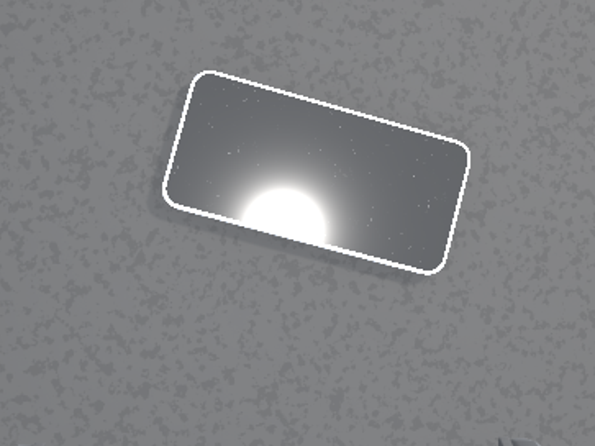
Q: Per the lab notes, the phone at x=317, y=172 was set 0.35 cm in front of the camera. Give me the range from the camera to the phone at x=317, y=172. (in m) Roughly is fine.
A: Roughly 0.35 m. The 0.35 cm figure must have the wrong number or unit.
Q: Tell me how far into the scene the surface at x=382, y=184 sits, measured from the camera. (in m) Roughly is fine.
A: 0.36 m
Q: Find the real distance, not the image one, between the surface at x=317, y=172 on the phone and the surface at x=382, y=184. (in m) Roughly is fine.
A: 0.04 m
